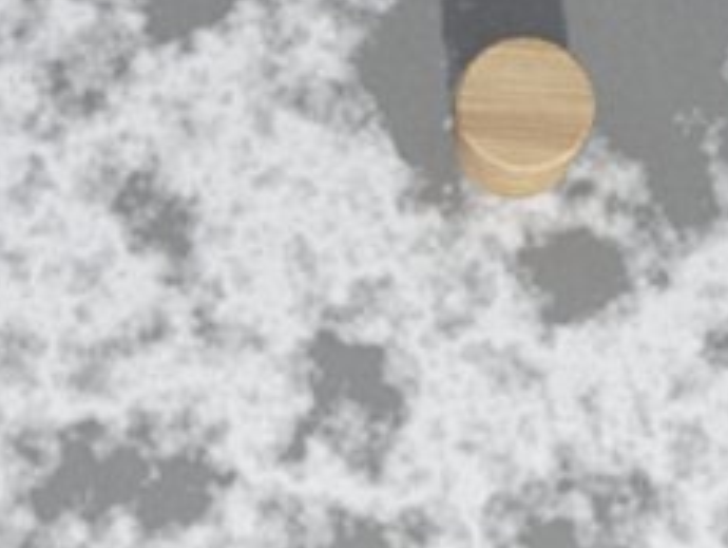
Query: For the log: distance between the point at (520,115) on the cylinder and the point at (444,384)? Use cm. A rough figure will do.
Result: 7 cm
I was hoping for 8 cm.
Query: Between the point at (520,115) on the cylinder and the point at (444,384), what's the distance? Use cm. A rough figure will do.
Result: 7 cm
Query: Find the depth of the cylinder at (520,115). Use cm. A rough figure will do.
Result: 23 cm
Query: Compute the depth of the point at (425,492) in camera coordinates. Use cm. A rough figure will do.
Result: 26 cm
